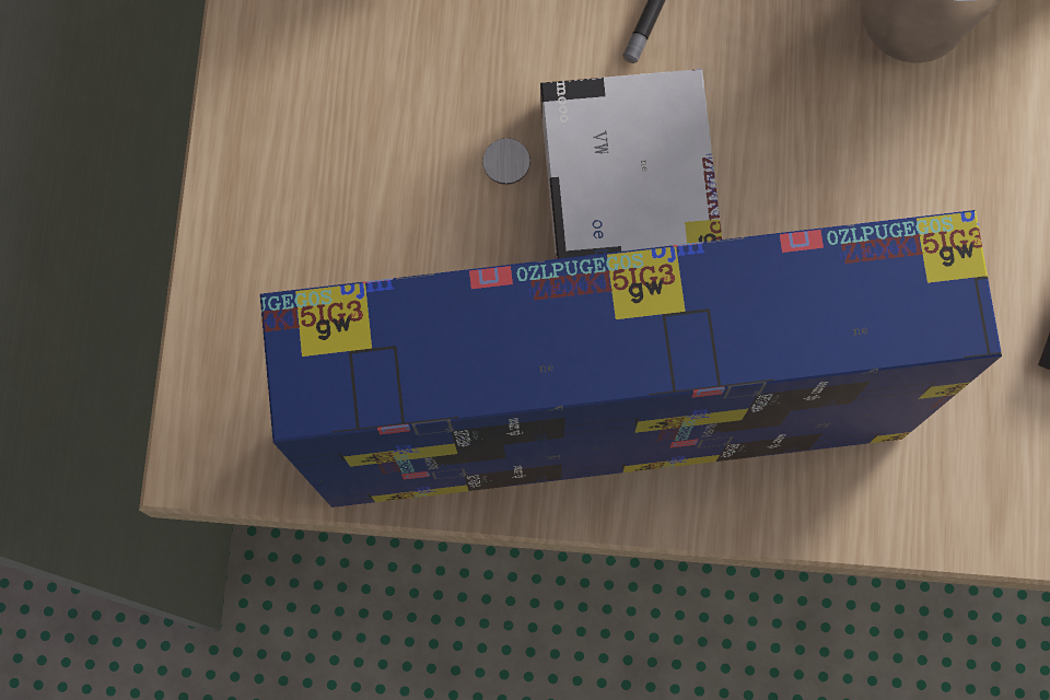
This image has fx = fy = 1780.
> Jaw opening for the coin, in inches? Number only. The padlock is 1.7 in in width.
0.8
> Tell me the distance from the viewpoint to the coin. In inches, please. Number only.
32.9
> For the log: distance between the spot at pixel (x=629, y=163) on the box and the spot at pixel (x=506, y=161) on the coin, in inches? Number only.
2.4
